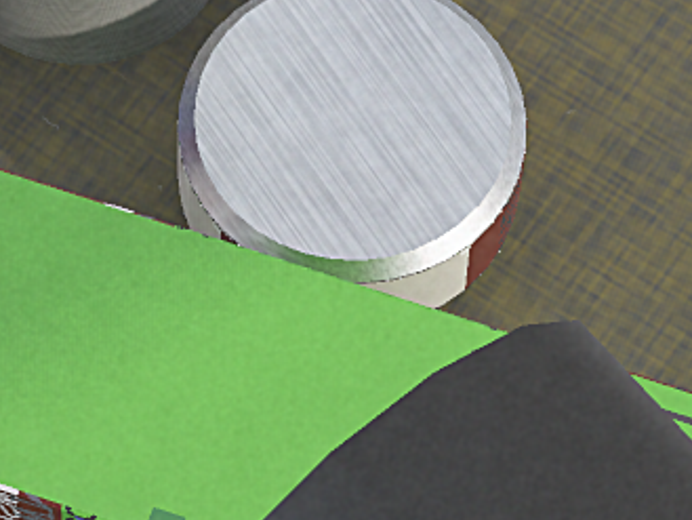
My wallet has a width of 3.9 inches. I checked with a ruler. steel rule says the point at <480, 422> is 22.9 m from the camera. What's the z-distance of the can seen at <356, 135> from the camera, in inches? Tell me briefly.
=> It's 44.7 inches away.
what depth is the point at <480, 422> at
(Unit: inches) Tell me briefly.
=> That 22.9 m doesn't fit this picture. I'd estimate 22.9 inches.
